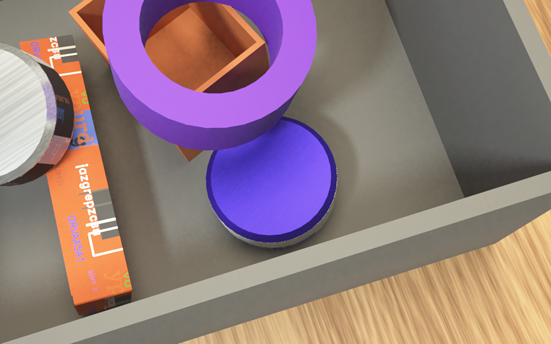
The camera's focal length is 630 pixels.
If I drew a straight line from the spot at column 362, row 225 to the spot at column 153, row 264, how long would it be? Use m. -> 0.144
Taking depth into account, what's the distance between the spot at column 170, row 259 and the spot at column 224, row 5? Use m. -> 0.172
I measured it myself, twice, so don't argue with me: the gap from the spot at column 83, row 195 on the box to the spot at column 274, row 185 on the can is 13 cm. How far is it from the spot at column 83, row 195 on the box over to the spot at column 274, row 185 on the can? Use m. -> 0.13
